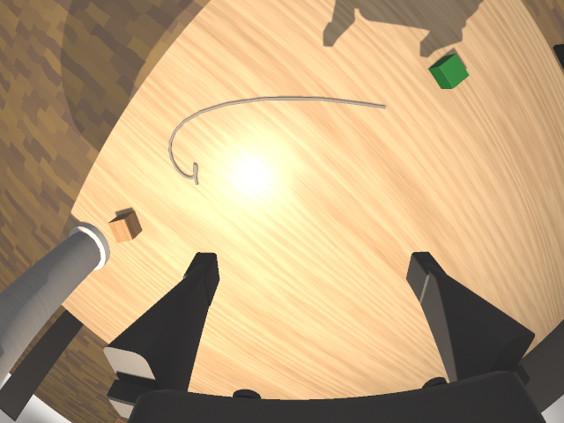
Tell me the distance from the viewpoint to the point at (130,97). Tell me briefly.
Along the camera's viewing axis, the point at (130,97) is 105.7 centimeters out.
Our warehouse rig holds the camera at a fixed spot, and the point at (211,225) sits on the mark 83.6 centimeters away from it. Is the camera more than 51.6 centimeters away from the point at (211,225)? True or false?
True.
